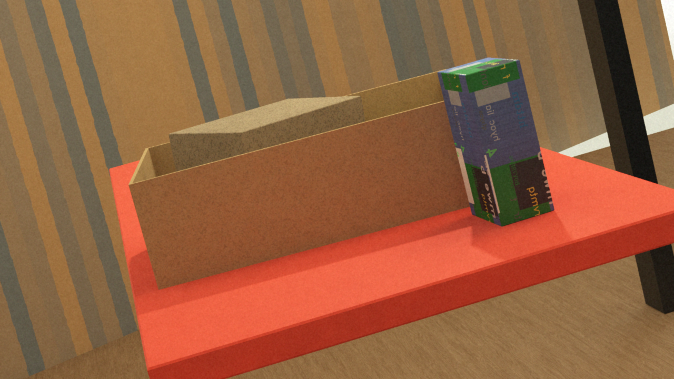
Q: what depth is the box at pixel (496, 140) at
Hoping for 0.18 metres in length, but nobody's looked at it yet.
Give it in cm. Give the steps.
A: True span ~ 17.1 cm
Endpoints: (477, 60), (516, 222)
Span in pixels = sqrt((516 - 477)**2 + (222 - 60)**2) = 167 px
Focal length ~ 1420 px
Depth = focal length * true span / span in pixels = 1420 * 17.1 / 167 = 145.4 cm
